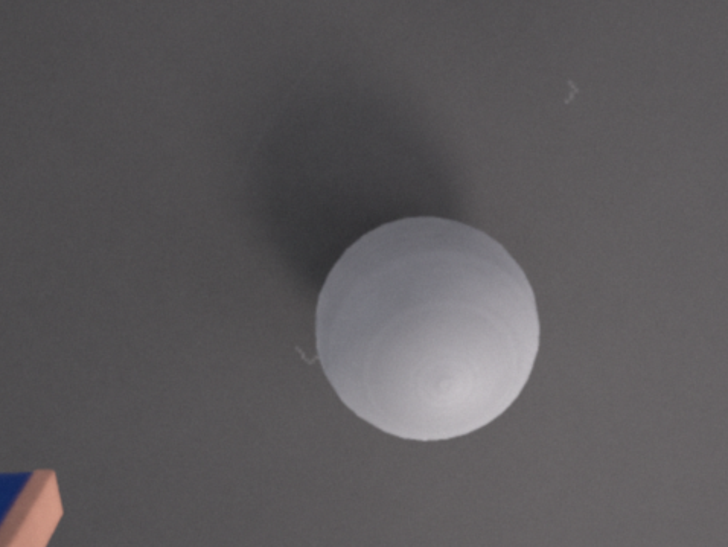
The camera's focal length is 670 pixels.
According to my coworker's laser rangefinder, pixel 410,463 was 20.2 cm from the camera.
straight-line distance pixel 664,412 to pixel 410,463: 7.7 cm.
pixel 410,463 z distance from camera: 20.2 cm.
